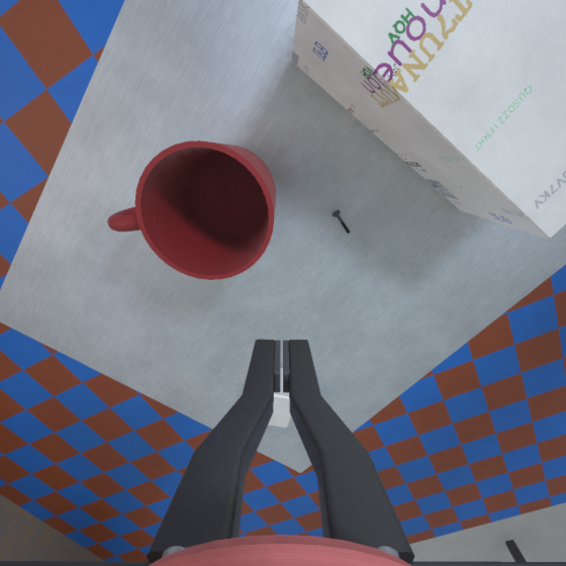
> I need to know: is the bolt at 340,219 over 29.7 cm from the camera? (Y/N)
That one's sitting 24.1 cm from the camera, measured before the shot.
N.
